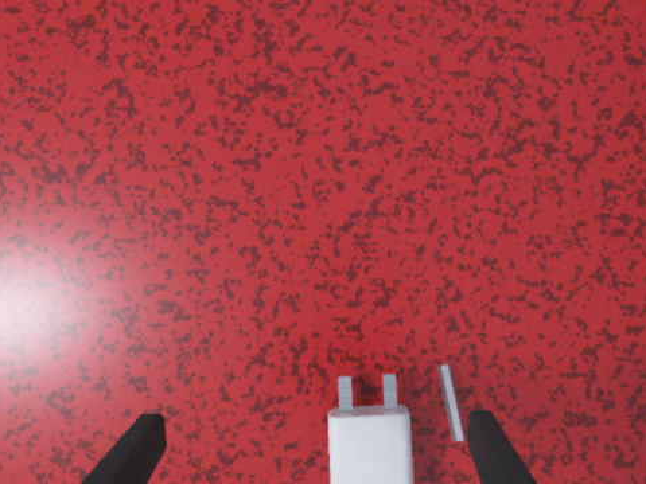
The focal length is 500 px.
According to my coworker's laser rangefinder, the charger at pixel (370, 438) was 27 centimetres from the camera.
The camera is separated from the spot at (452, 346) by 30 centimetres.
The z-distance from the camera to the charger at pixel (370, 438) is 27 centimetres.
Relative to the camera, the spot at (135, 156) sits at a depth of 32 centimetres.
